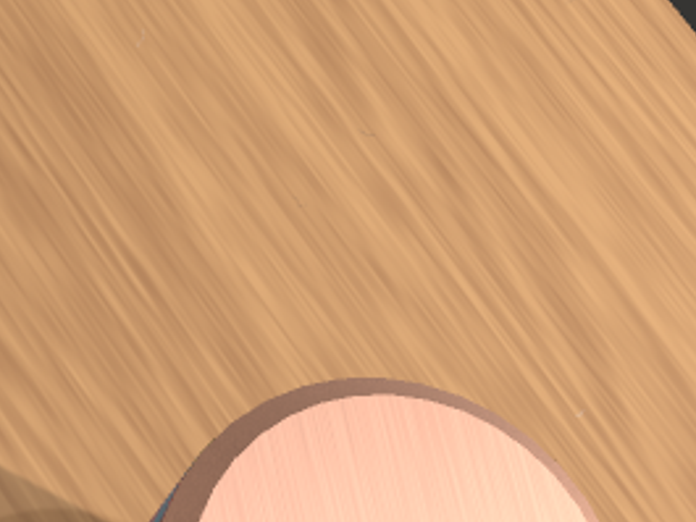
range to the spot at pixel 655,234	0.414 meters
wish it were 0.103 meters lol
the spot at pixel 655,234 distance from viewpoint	0.414 meters
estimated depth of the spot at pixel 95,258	0.369 meters
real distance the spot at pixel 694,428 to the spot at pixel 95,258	0.136 meters
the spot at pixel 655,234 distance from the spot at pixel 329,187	0.077 meters
